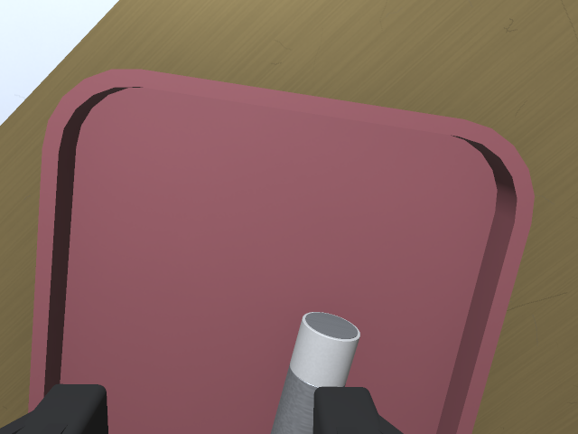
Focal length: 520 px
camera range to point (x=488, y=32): 15.3 cm
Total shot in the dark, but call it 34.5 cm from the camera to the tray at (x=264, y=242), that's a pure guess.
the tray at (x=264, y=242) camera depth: 16.2 cm
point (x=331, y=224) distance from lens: 16.2 cm
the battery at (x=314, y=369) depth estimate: 15.3 cm
